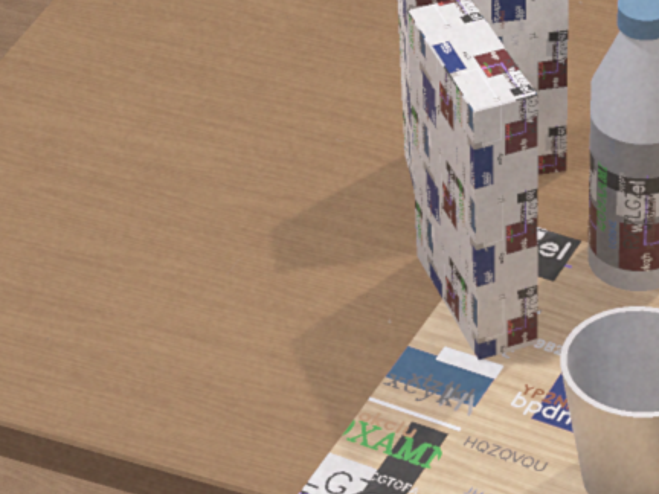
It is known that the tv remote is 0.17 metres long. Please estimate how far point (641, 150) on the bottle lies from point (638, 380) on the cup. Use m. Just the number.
0.13
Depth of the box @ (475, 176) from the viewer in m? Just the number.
1.26
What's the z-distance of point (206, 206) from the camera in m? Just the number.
1.46
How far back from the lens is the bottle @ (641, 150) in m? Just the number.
1.32
